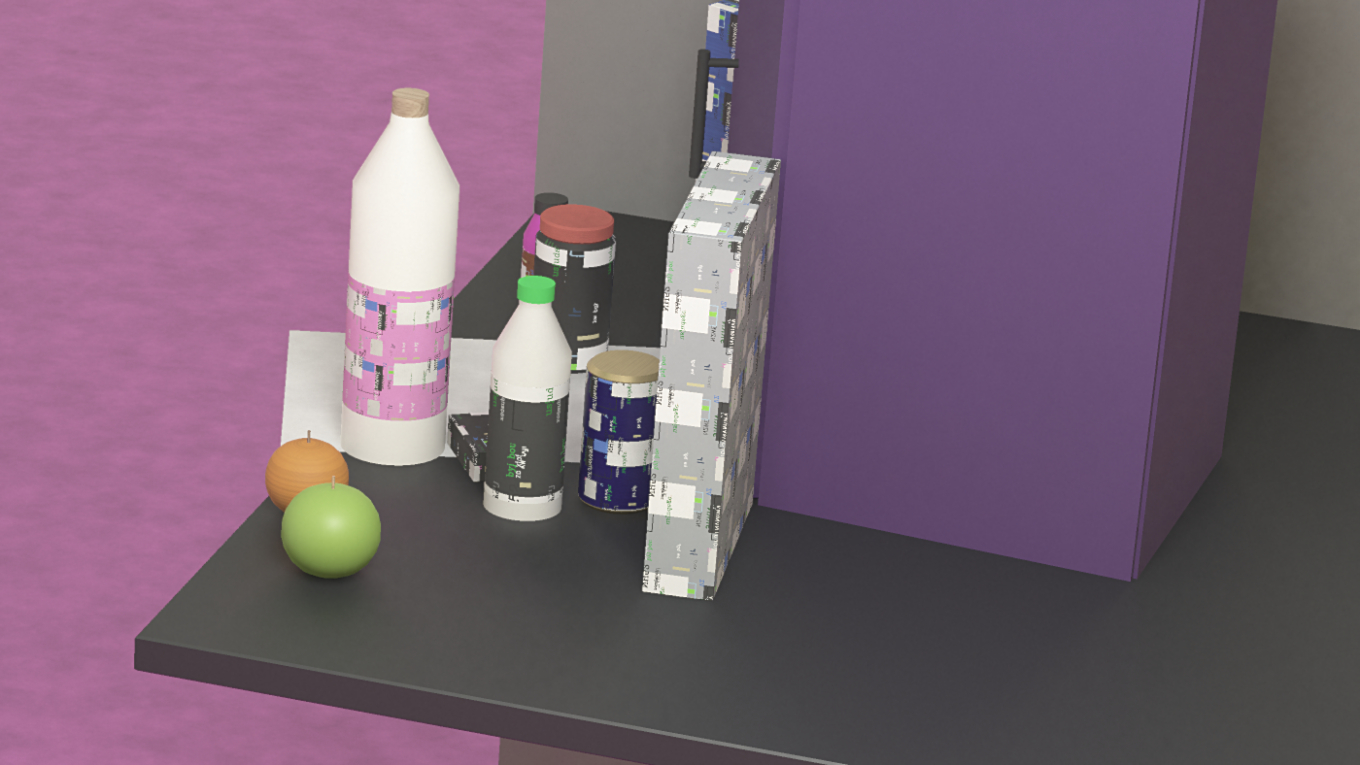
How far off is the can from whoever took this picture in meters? 3.76
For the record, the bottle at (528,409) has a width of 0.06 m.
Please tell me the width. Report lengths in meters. 0.06
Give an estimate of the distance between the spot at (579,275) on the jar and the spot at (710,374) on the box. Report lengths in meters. 0.45
